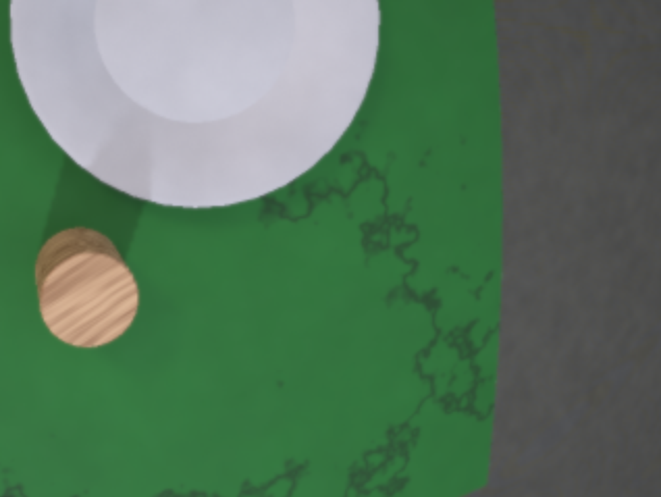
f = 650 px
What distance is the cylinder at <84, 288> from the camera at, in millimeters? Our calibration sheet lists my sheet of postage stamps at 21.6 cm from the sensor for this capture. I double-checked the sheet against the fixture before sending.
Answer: About 249 mm.
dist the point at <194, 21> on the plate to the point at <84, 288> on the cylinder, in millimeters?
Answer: Around 131 mm.
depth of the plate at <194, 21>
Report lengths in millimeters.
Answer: That's 282 mm.
